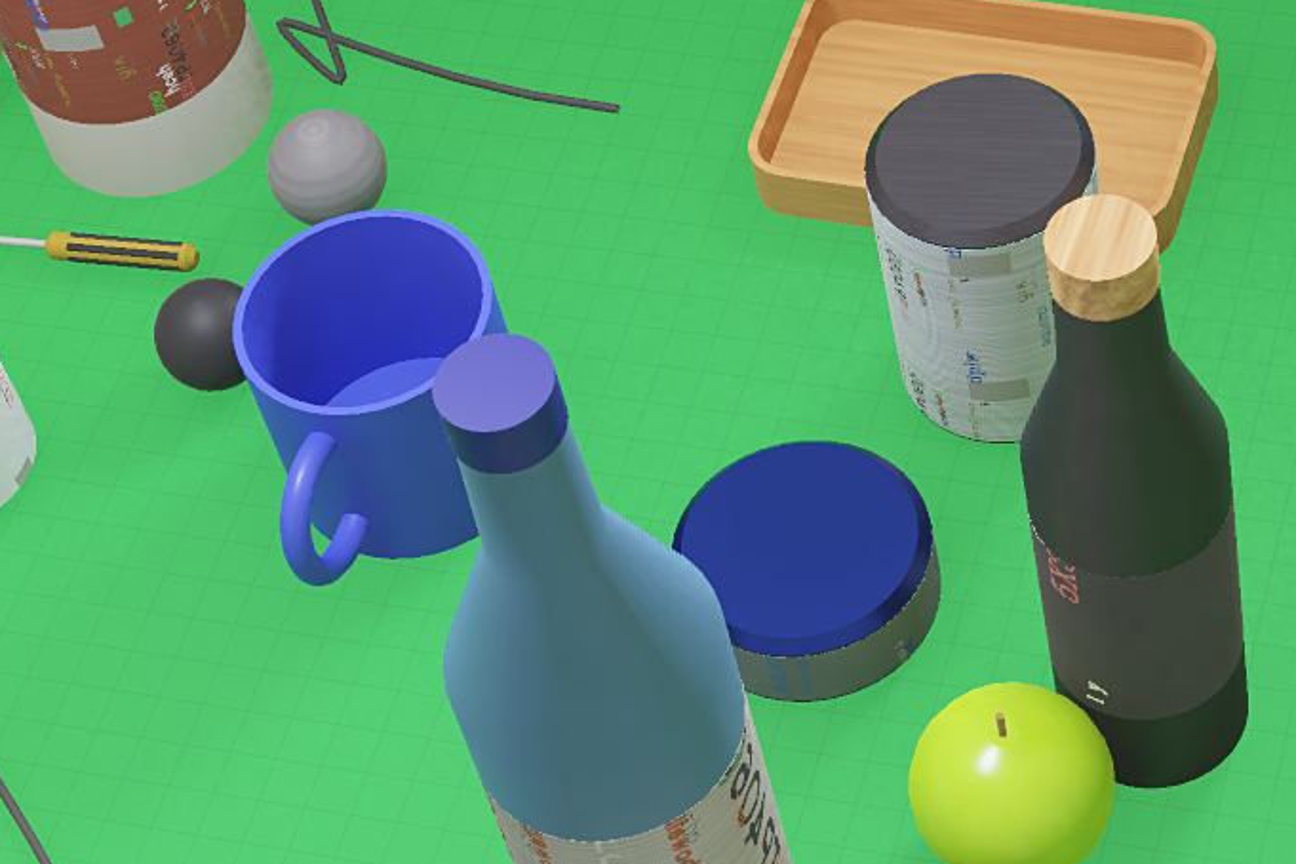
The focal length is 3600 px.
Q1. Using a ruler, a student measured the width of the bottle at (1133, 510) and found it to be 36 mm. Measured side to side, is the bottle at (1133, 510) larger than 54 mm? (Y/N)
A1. N

